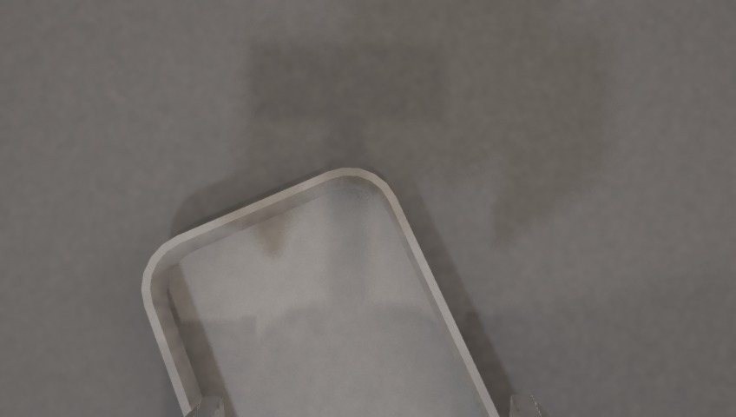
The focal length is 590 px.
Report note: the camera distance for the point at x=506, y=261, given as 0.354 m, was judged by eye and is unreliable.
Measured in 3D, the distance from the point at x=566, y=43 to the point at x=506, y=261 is 0.092 m.
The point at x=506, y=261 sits 0.218 m from the camera.
